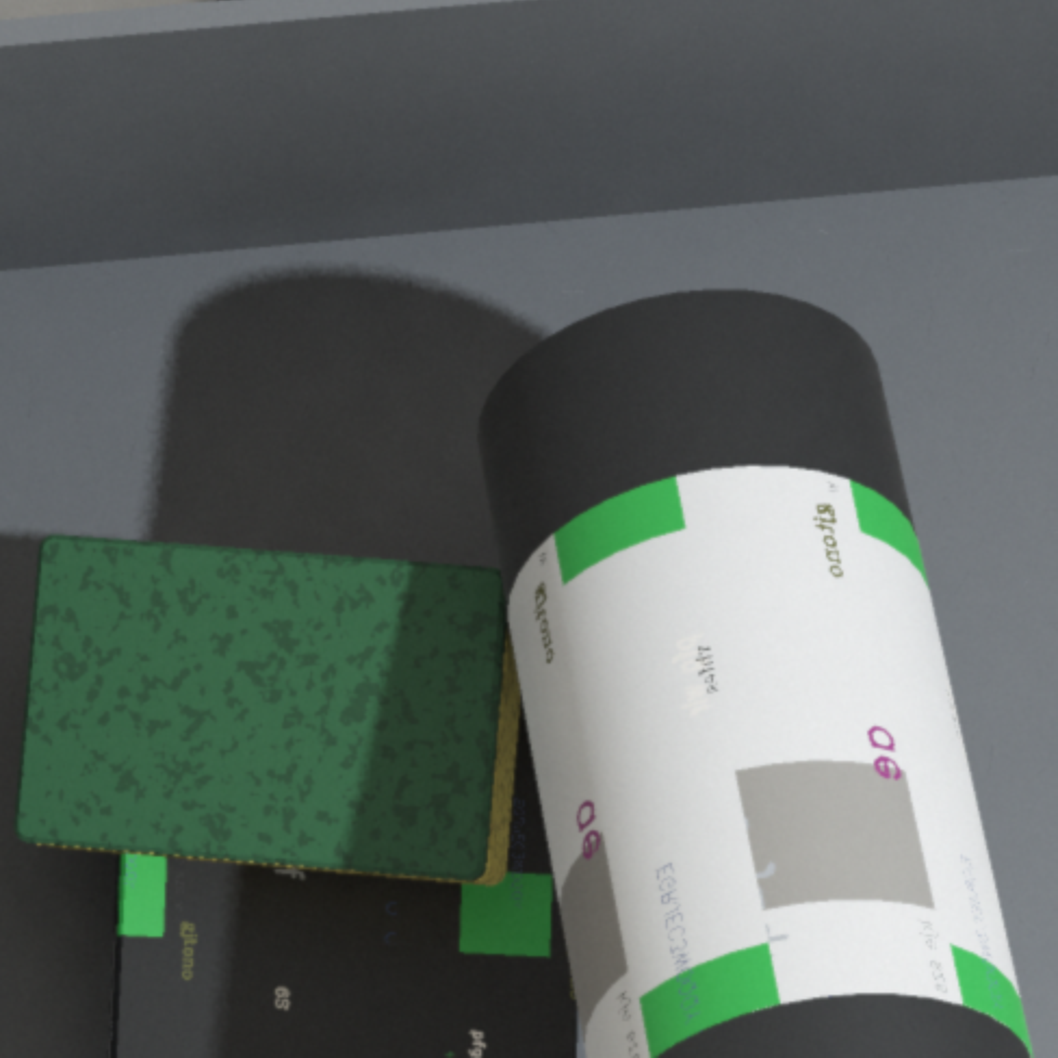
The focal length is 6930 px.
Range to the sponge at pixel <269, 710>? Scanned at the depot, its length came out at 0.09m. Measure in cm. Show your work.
Real span = 9.0 cm (your figure)
Opposite edges: (26, 686), (516, 728)
Apparent span = sqrt((516 - 26)^2 + (728 - 686)^2) = 492 px
Depth = focal length * real span / apparent span = 6930 * 9.0 / 492 = 126.8 cm
